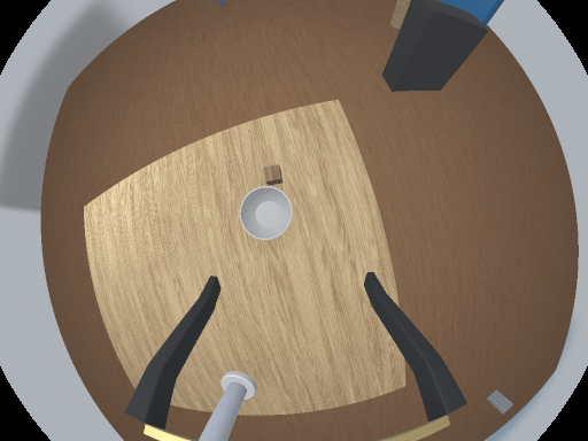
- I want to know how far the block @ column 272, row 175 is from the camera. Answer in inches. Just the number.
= 15
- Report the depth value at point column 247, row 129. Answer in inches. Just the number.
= 16.7
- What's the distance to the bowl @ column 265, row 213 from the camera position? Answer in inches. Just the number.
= 15.9
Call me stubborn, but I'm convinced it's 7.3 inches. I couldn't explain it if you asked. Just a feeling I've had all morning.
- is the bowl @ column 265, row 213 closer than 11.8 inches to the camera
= no
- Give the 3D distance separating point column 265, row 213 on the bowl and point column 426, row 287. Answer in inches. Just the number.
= 50.8
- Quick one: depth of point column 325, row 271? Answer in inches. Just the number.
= 15.3
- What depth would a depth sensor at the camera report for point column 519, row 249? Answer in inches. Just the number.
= 41.3
